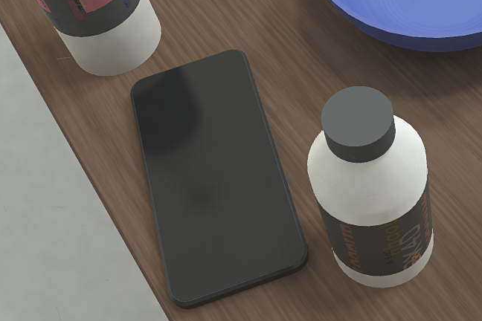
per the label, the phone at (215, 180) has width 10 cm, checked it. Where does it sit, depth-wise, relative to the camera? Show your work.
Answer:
Physical size = 10.0 cm, as given
Edges: (150, 198), (278, 157)
Size in the image = √((278 − 150)² + (198 − 157)²) = 134 px
Focal length ≈ 820 px
Depth = focal length × physical size / size in the image = 820 × 10.0 / 134 = 61.2 cm
